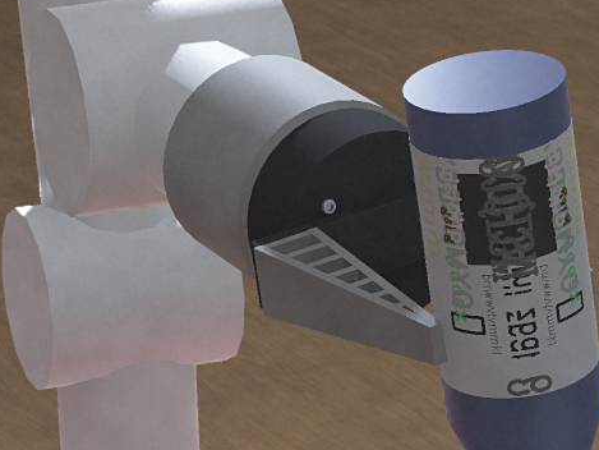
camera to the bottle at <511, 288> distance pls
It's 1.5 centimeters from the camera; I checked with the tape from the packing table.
Roughly 126 centimeters. The 1.5 centimeters figure must have the wrong number or unit.
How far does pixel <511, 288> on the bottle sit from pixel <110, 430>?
48 centimeters.
